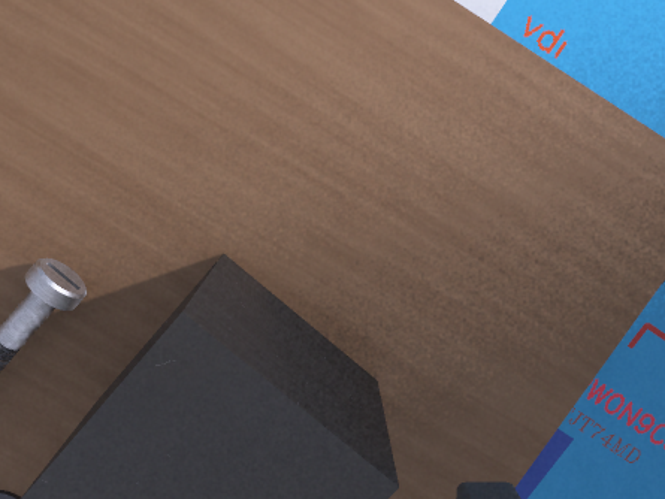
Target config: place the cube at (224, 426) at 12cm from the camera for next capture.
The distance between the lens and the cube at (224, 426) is 13.5cm.
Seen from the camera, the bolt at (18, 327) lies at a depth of 17.7cm.
